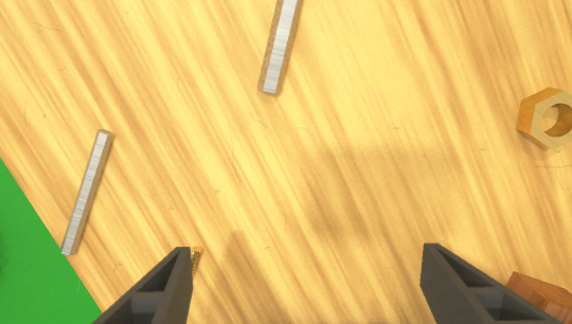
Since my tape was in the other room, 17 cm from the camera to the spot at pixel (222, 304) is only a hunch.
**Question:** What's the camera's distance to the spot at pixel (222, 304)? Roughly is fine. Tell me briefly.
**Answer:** 21 cm, roughly.

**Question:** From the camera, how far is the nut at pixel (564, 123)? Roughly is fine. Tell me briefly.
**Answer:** About 19 cm.

